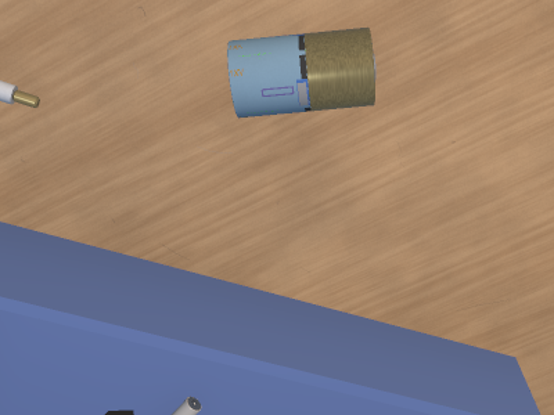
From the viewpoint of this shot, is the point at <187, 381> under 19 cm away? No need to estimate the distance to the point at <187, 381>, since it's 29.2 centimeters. no
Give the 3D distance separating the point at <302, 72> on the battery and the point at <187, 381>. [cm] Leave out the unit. 14.6
